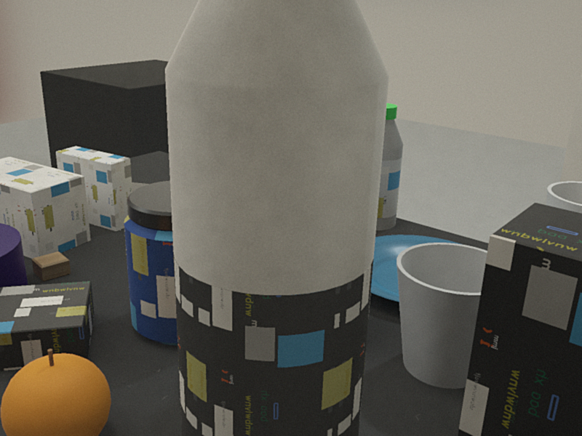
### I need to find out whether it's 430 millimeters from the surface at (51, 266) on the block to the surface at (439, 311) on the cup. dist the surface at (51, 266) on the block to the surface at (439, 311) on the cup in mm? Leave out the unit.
356

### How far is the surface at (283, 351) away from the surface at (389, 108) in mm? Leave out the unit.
466

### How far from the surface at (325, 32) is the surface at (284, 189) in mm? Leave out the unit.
56

